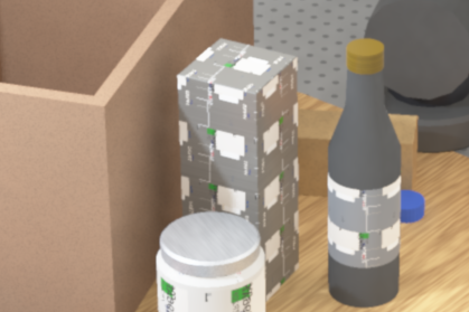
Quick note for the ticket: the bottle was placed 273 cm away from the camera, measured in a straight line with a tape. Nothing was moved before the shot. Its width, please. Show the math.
Depth = 273.0 cm (from the question)
Edges: (328, 172), (400, 172)
Span in pixels = 400 - 328 = 72 px
Focal length ≈ 2620 px
Actual span = depth · span in pixels / focal length = 273.0 · 72 / 2620 = 7.5 cm
